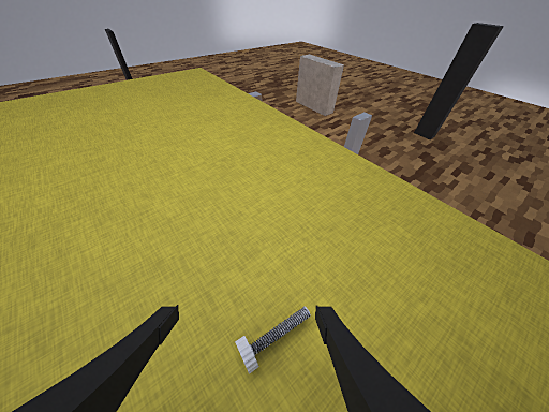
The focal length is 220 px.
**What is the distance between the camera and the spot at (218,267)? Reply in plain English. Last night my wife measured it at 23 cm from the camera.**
Based on your figure, 23 cm.

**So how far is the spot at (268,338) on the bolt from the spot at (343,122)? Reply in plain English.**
It comes to 316.8 cm.

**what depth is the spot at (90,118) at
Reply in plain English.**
That's 44.6 cm.

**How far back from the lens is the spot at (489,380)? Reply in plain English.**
Depth: 17.2 cm.

